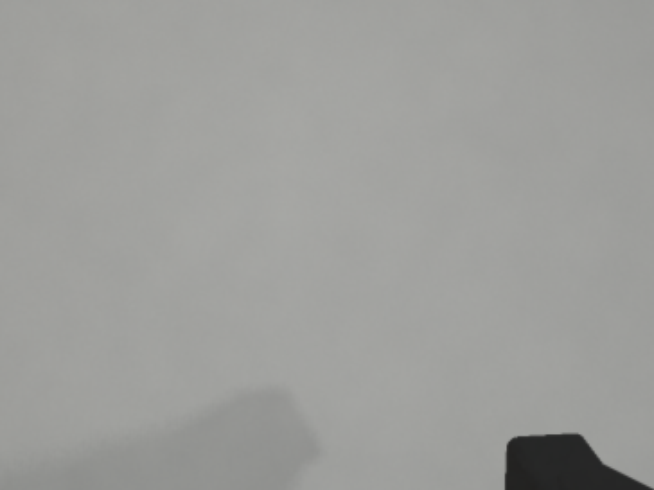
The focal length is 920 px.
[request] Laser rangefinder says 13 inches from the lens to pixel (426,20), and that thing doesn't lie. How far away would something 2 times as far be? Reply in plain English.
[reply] Going by the figure you gave, it's 26 inches.
